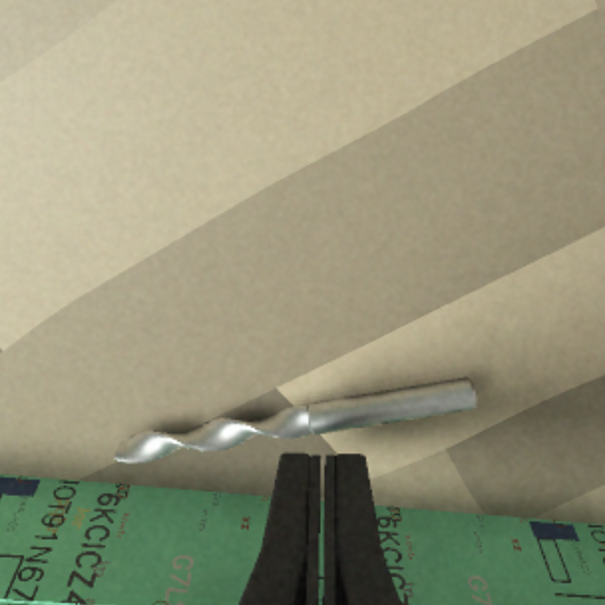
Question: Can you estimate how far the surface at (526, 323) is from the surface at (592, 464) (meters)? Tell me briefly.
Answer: My estimate is 0.052 meters.

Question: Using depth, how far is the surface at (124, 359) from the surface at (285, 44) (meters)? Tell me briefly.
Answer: Close to 0.074 meters.

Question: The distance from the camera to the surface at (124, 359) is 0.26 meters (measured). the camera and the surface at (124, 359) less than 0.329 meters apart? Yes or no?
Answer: yes

